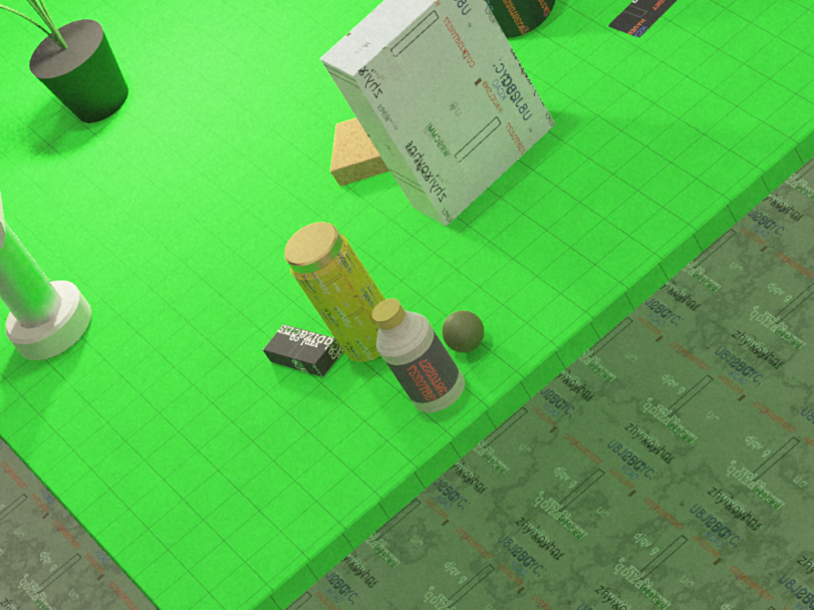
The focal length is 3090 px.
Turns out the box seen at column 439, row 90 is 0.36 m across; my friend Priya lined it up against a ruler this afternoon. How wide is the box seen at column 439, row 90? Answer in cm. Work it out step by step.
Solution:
Actual size = 36.0 cm (from the question)
There's nothing to calculate: the width is 36.0 cm.
